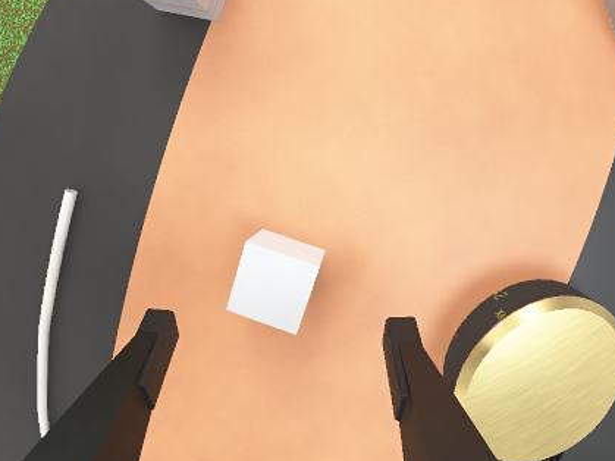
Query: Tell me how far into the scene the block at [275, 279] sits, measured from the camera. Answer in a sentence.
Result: Its depth is about 16.4 centimetres.
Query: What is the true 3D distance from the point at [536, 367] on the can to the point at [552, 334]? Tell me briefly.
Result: About 1.6 centimetres, straight-line.
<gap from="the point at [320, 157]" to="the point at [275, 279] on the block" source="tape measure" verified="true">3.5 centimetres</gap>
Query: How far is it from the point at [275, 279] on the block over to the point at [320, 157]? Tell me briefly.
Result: According to the information above, 3.5 centimetres.
